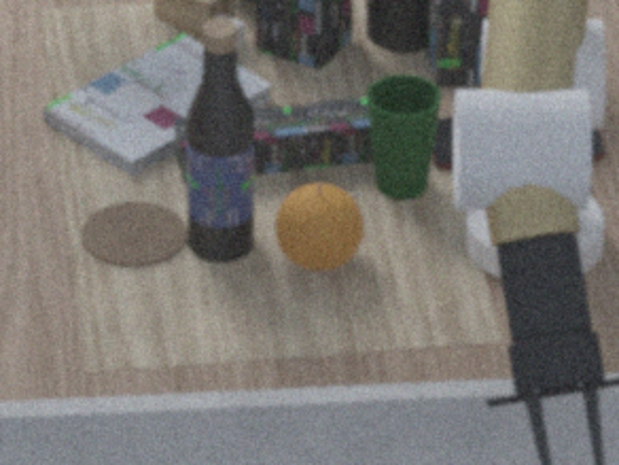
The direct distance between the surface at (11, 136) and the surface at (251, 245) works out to 0.29 metres.
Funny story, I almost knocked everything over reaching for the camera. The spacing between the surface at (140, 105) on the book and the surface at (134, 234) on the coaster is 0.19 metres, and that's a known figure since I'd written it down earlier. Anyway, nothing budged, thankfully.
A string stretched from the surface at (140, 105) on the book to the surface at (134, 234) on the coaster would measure 0.19 metres.
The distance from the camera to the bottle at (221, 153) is 3.56 metres.
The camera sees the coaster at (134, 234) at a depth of 3.66 metres.
